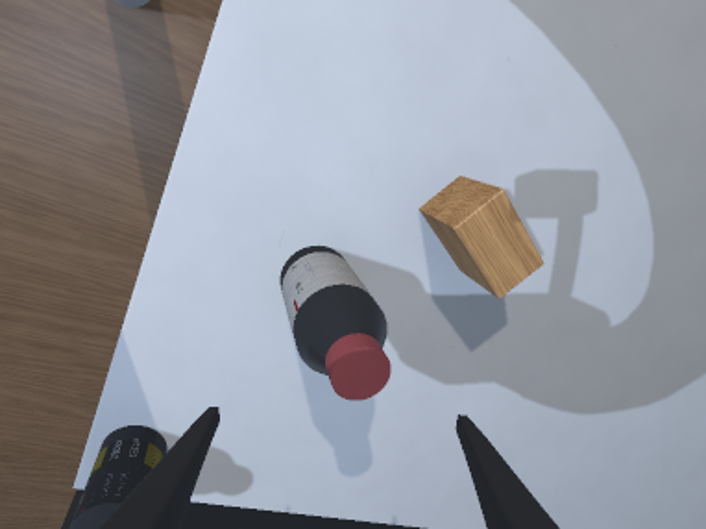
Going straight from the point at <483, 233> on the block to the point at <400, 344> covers 0.13 metres.
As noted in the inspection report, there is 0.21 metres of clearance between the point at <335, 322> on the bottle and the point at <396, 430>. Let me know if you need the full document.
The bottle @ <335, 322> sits 0.21 metres from the camera.
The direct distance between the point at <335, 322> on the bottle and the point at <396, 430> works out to 0.21 metres.
